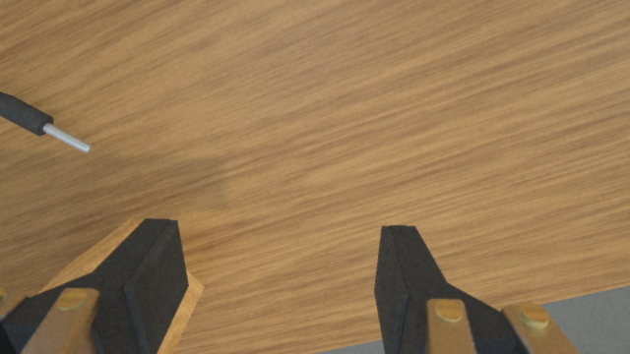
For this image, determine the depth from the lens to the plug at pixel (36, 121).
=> The range from the camera to the plug at pixel (36, 121) is 13.5 cm.
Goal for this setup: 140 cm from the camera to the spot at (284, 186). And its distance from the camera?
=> The range from the camera to the spot at (284, 186) is 14.9 cm.
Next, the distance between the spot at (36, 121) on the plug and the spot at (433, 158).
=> A string stretched from the spot at (36, 121) on the plug to the spot at (433, 158) would measure 15 cm.
